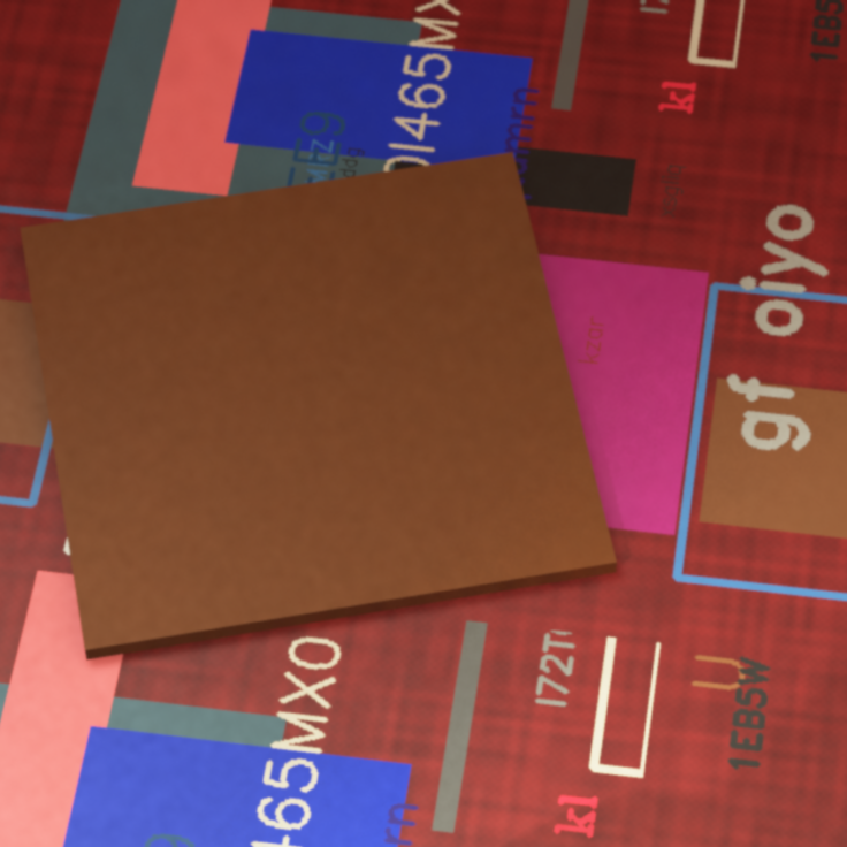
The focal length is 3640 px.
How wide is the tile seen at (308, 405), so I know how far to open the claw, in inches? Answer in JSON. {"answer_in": 4}
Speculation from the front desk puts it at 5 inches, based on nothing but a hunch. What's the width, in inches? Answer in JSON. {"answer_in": 4}
